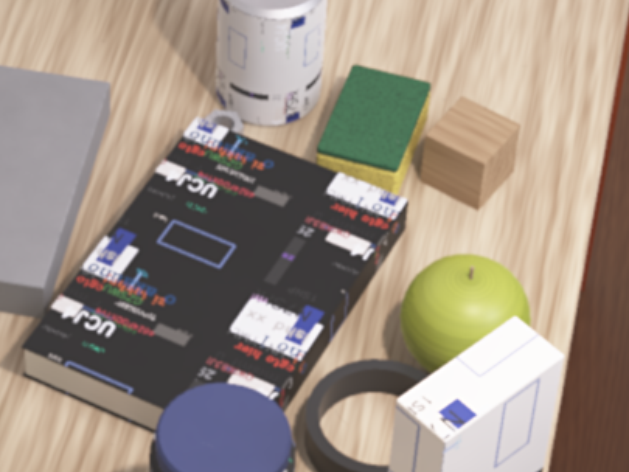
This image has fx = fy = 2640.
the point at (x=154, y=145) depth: 1.8 m.
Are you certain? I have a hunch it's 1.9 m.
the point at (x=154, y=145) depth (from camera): 1.8 m.
